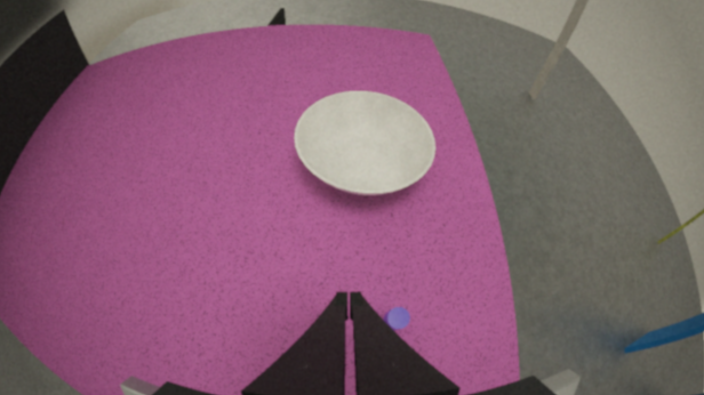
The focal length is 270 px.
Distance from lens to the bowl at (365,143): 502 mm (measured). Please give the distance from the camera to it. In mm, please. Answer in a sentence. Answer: The camera sees the bowl at (365,143) at a depth of 502 mm.
